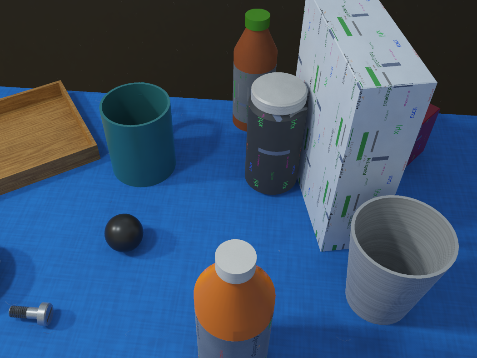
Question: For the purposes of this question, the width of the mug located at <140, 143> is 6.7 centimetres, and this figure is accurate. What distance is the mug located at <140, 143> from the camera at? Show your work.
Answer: Actual span = 6.7 cm (given)
Endpoints: (106, 138), (172, 131)
Span in the image = sqrt((172 - 106)^2 + (138 - 131)^2) = 66 px
Focal length ≈ 500 px
Distance = focal length * actual span / span in the image = 500 * 6.7 / 66 = 50.8 cm
